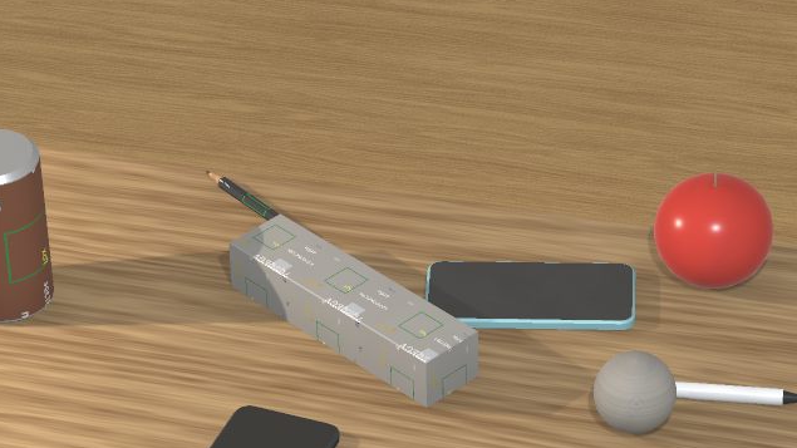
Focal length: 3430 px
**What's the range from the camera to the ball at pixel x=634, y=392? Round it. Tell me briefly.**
7 feet from the camera.

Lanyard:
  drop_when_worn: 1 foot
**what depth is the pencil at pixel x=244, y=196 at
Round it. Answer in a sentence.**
The depth is 8 feet.

